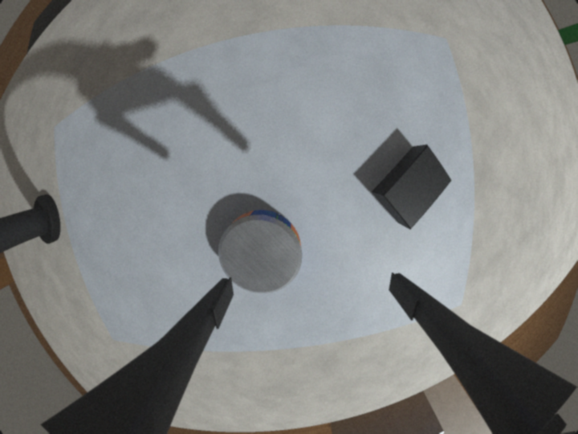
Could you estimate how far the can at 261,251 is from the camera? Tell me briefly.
About 8.3 inches from the camera.
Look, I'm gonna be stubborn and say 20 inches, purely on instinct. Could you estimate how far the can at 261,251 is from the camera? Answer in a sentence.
It's about 8.3 inches away.
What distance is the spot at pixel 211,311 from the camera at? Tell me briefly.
Roughly 3.2 inches.
